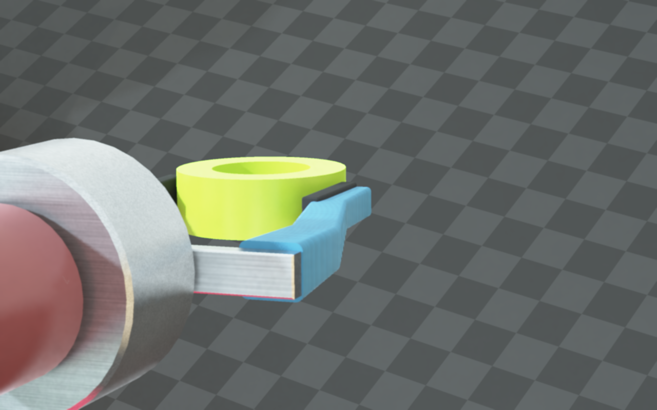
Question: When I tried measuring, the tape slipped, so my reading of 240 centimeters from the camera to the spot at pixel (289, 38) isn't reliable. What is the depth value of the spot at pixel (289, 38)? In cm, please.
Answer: 240.1cm

